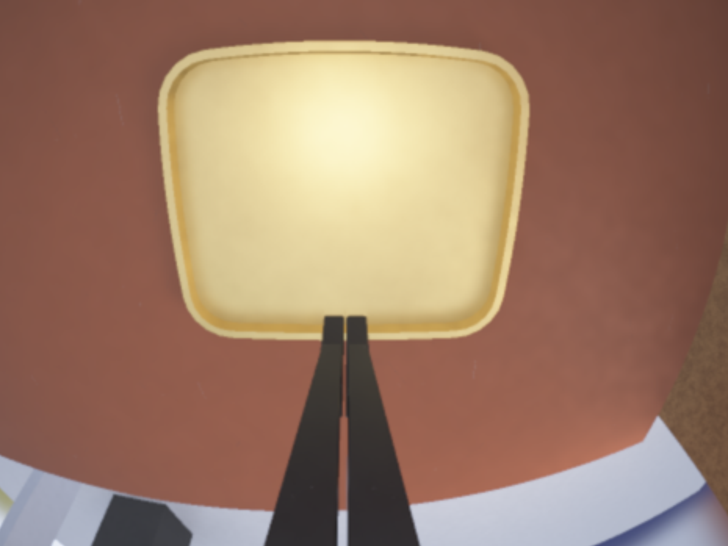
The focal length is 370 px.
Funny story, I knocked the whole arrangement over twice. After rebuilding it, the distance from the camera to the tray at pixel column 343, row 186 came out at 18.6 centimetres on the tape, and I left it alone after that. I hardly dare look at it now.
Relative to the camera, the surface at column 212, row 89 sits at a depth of 15.9 centimetres.
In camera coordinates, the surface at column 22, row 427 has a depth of 28.1 centimetres.
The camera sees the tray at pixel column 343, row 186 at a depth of 18.6 centimetres.
